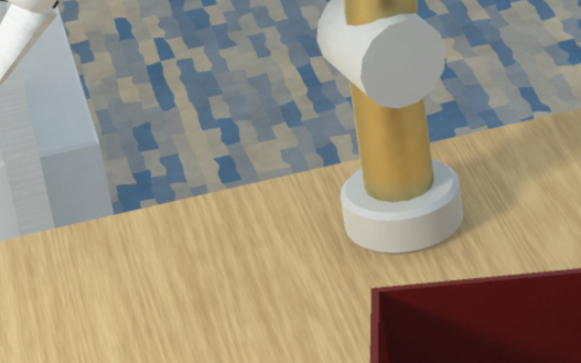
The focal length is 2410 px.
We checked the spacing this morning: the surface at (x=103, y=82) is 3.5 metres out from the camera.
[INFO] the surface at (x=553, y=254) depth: 1.68 metres
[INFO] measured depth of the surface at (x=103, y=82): 3.5 metres
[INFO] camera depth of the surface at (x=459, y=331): 1.47 metres
